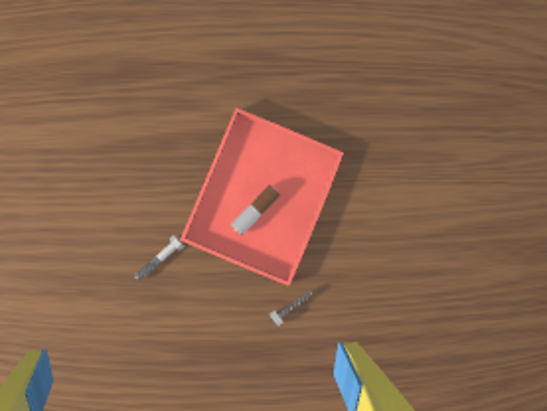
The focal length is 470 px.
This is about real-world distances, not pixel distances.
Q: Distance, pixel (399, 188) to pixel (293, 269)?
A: Roughly 130 mm.
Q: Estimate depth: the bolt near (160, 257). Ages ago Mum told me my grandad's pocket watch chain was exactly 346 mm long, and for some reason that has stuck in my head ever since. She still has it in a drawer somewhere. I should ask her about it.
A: Roughly 420 mm.
